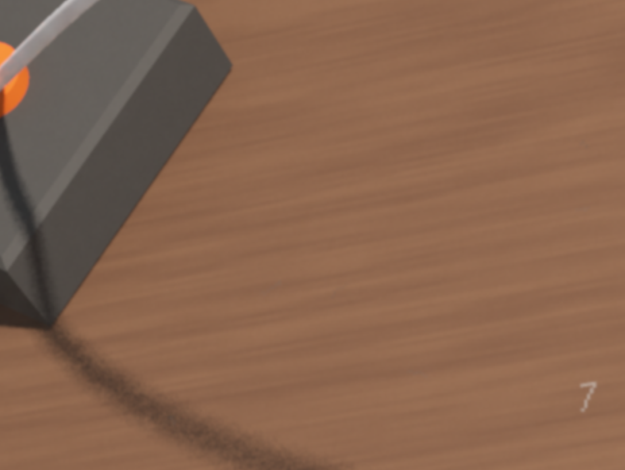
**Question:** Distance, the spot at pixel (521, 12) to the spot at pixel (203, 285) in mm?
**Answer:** 95 millimetres

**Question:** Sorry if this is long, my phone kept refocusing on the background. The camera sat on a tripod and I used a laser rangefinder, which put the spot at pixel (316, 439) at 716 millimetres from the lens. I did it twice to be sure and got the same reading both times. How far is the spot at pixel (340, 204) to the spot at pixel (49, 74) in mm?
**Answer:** 73 millimetres

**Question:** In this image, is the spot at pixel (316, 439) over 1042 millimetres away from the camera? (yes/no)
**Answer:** No

